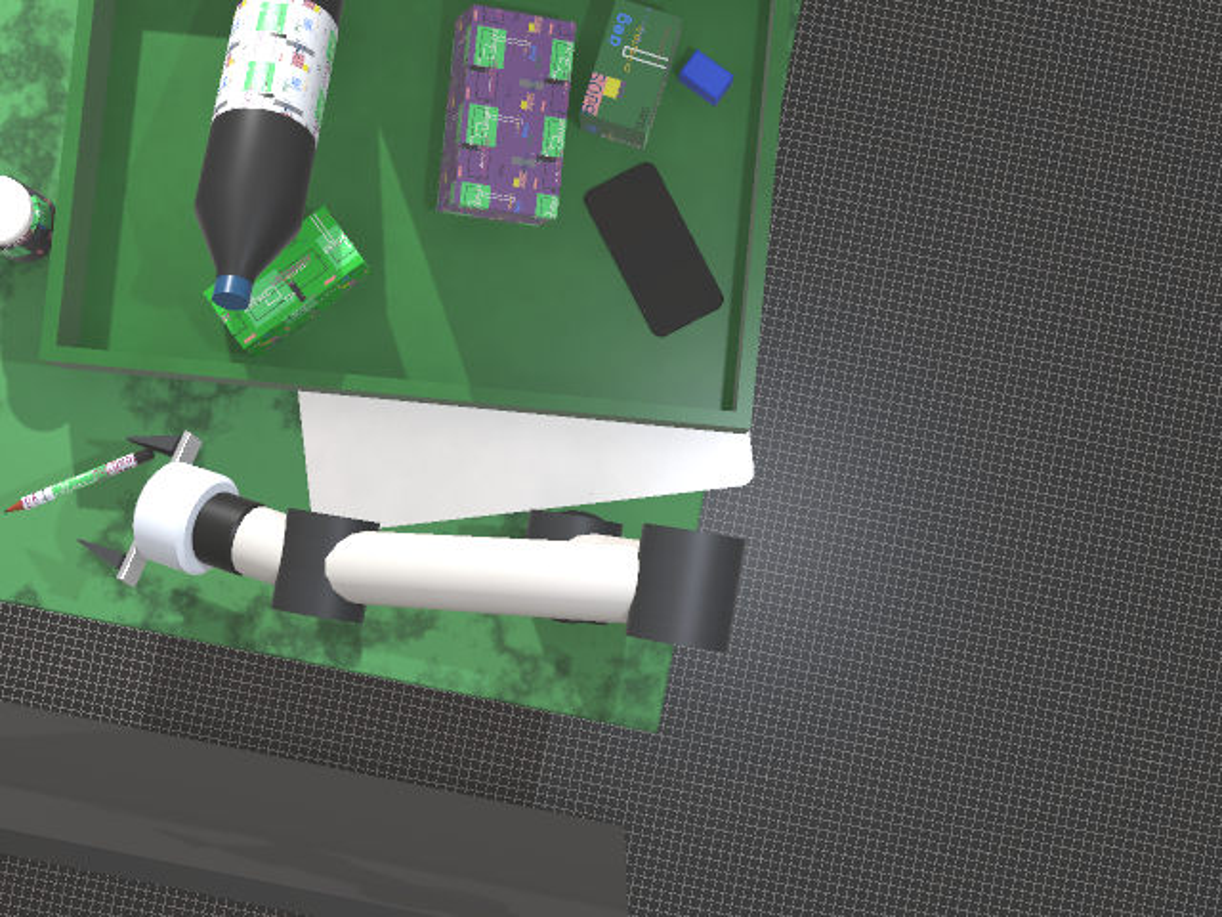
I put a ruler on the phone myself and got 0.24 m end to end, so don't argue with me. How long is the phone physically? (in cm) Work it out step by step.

Actual size ≈ 24.0 cm (as stated)
Answer: 24.0 cm
